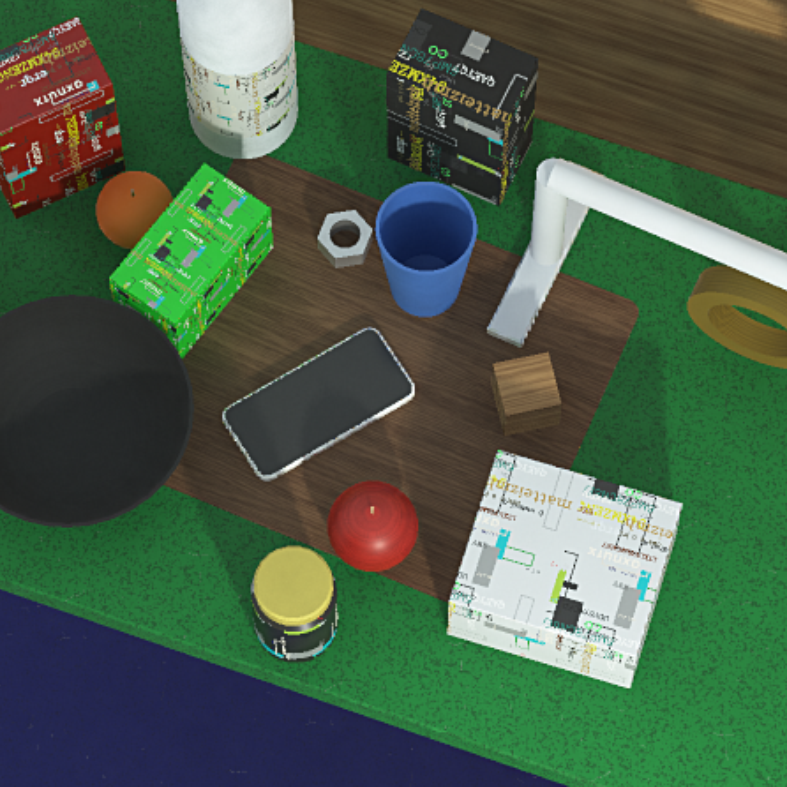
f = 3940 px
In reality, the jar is 0.06 m wide.
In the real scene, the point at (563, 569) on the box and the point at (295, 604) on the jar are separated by 0.2 m, point to point.
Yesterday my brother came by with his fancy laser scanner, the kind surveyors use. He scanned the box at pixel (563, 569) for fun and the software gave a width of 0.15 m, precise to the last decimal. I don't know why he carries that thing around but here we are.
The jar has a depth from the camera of 2.99 m.
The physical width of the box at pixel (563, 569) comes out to 0.15 m.
